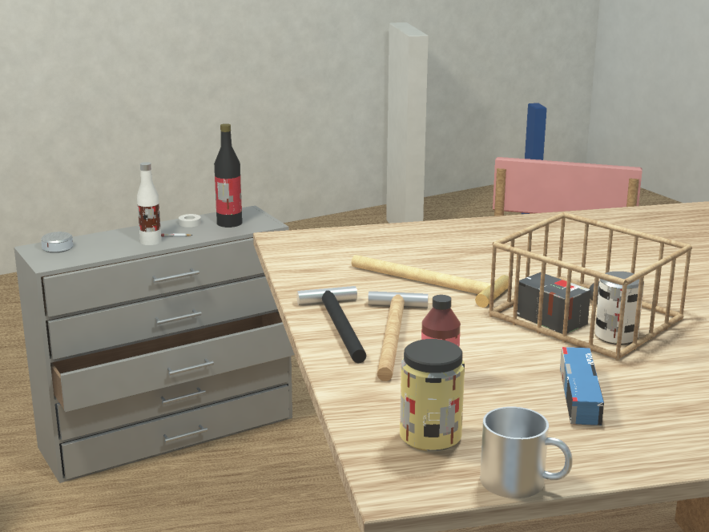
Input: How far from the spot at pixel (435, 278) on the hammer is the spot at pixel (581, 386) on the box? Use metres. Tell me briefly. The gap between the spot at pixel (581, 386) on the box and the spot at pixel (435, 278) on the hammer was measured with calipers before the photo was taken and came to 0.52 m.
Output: It's 0.52 m, as stated.
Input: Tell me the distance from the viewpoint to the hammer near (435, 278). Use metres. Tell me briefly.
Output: 2.11 m.
